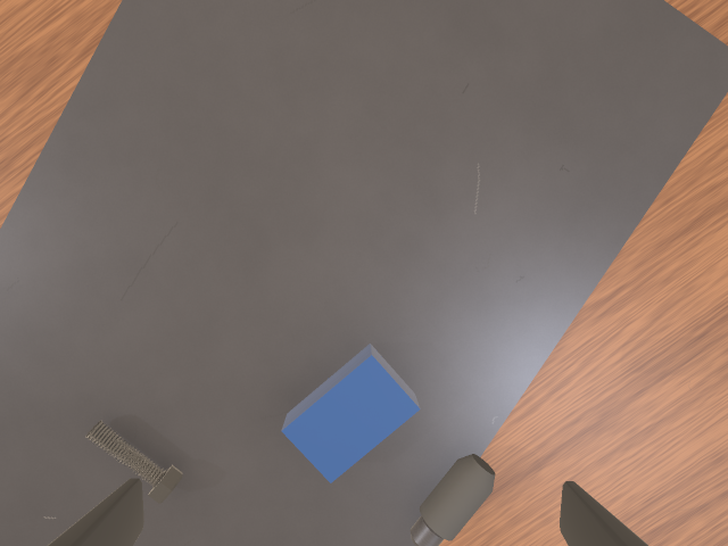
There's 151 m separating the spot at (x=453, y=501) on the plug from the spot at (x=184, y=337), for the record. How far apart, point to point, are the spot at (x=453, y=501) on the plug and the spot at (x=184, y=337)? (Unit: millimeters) About 151 millimetres, going by the photo. Is 151 m a typo?
